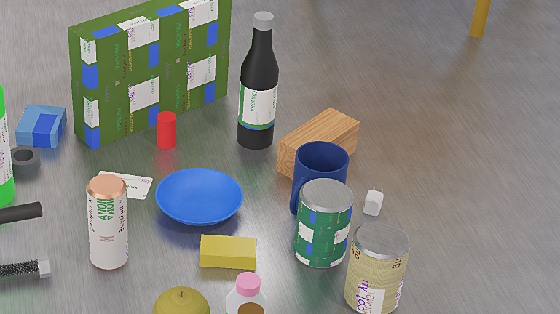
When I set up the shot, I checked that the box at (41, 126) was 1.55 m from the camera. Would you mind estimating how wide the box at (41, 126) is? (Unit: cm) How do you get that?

Depth = 155.0 cm (your figure)
Opposite edges: (18, 124), (63, 128)
Span in pixels = sqrt((63 - 18)^2 + (128 - 124)^2) = 45 px
Focal length ≈ 960 px
Physical span = depth * span in pixels / focal length = 155.0 * 45 / 960 = 7.3 cm
